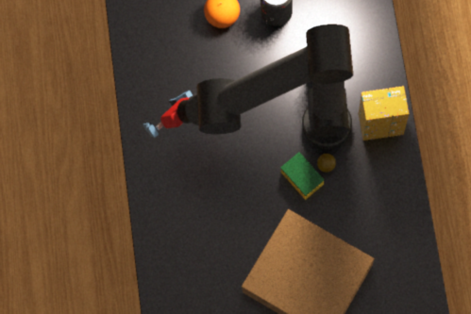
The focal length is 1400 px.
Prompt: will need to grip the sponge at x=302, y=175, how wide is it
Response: Roughly 0.06 m.

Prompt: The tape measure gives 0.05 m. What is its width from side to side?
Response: 0.05 m.

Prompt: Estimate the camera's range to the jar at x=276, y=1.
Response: Roughly 2.65 m.

